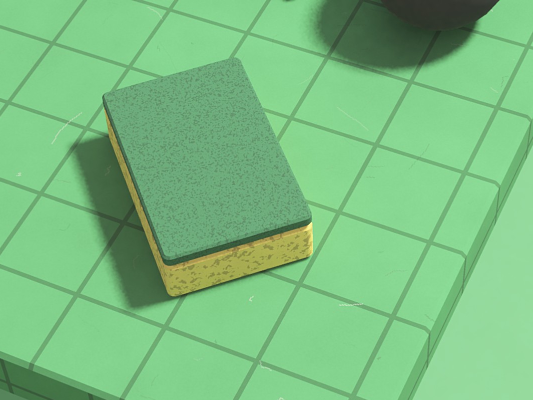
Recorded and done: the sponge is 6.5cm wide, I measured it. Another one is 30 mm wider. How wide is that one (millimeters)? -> 95 mm
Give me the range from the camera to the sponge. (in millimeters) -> 635 mm
